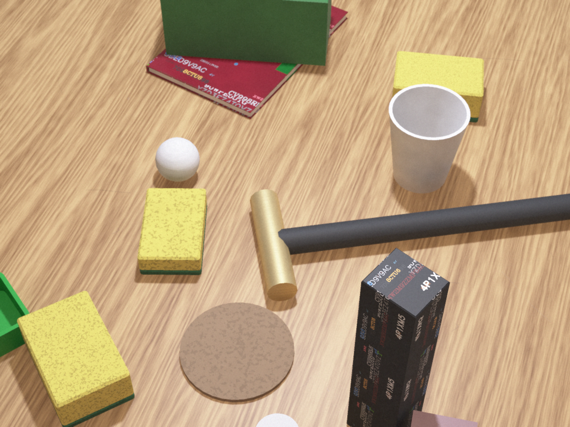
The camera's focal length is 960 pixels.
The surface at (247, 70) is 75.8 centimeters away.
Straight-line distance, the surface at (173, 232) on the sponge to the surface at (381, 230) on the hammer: 13.8 centimeters.
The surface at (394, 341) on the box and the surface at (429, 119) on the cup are 25.4 centimeters apart.
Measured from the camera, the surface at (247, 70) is 75.8 centimeters away.
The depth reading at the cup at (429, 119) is 68.3 centimeters.
